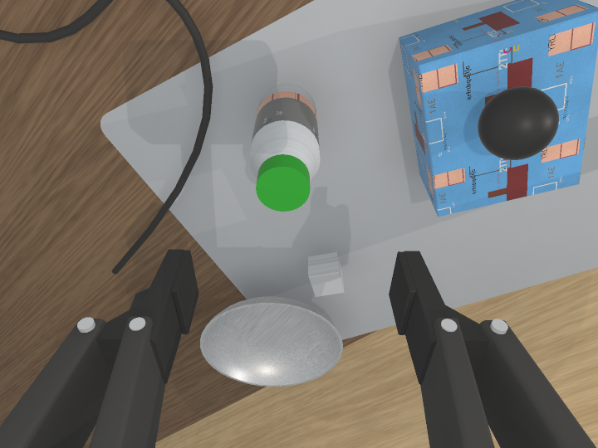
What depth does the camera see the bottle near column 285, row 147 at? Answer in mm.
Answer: 231
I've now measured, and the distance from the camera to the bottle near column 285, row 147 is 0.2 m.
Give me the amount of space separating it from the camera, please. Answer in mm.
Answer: 200
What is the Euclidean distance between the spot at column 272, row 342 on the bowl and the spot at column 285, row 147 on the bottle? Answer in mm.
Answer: 269
